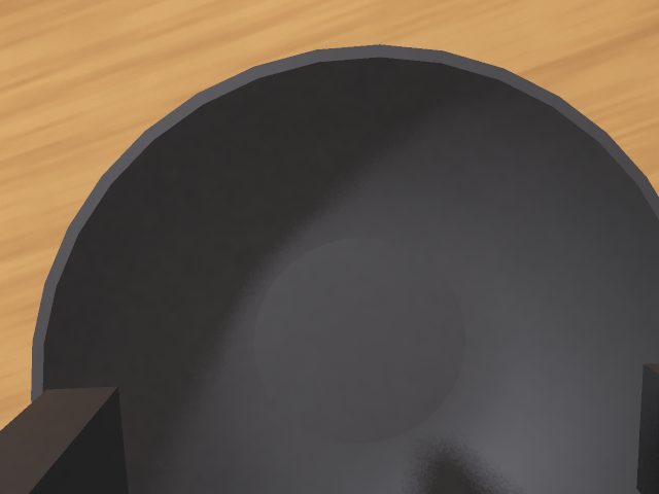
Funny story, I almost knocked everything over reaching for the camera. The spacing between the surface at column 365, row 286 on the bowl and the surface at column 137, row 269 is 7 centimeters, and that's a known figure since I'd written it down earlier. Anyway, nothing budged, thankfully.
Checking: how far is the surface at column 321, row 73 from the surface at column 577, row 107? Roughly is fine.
About 9 centimeters.
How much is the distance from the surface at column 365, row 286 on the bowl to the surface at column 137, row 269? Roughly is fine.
7 centimeters.
